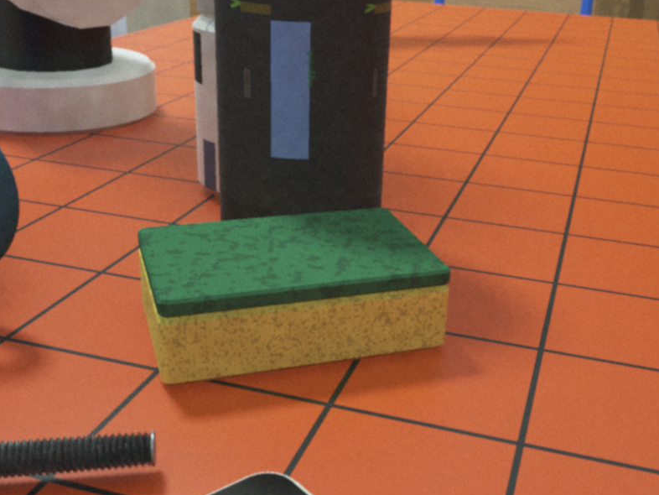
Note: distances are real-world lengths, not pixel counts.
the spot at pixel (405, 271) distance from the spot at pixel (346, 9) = 10.8 centimeters
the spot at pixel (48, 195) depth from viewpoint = 43.2 centimeters
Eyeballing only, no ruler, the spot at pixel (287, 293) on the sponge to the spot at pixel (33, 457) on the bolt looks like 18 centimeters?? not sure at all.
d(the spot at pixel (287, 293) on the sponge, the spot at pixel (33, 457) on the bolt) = 8.9 centimeters
